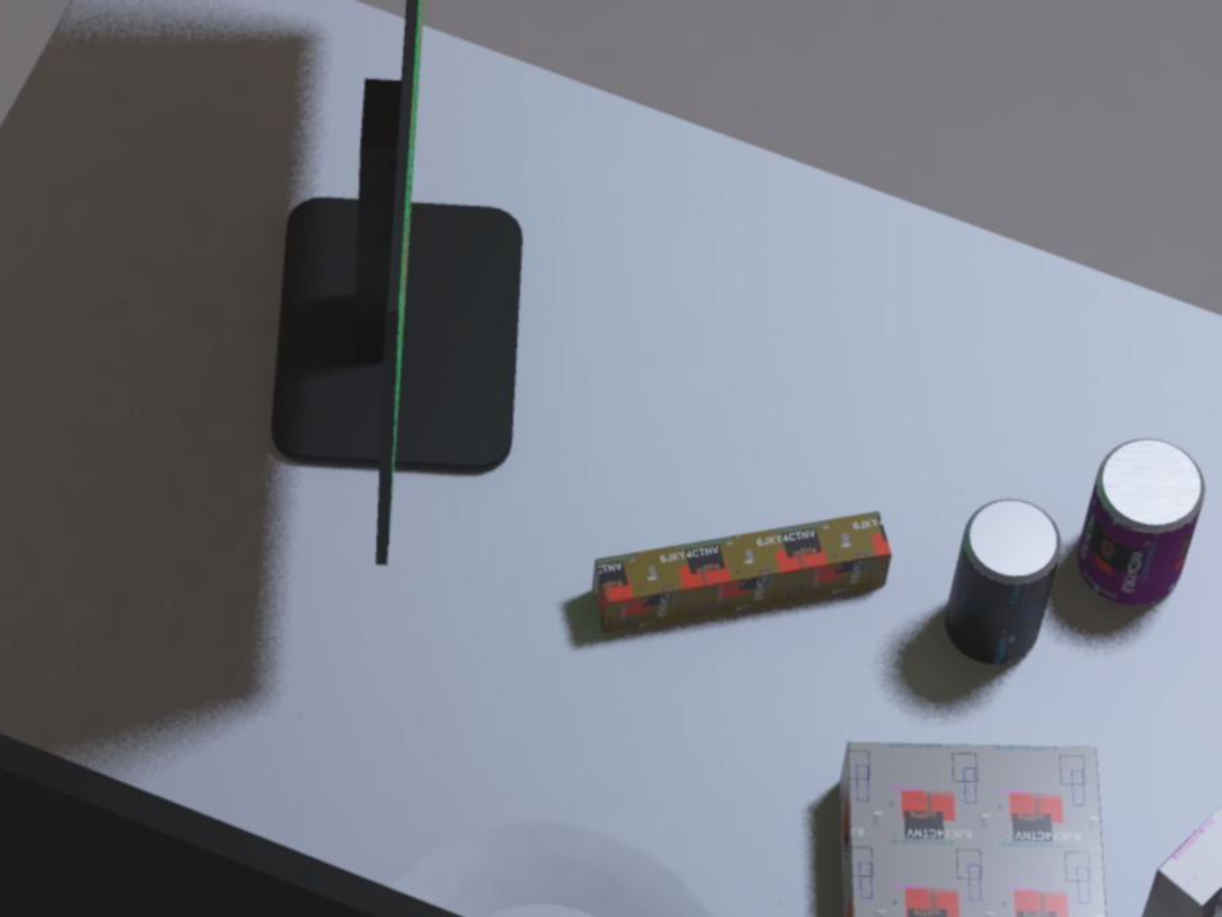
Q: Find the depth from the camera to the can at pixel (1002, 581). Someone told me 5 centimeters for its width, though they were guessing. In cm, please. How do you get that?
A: True size ≈ 6.4 cm
Edges: (955, 570), (1048, 593)
Size in the image = √((1048 - 955)² + (593 - 570)²) = 96 px
Focal length ≈ 5410 px
Depth = focal length × true size / size in the image = 5410 × 6.4 / 96 = 360.7 cm
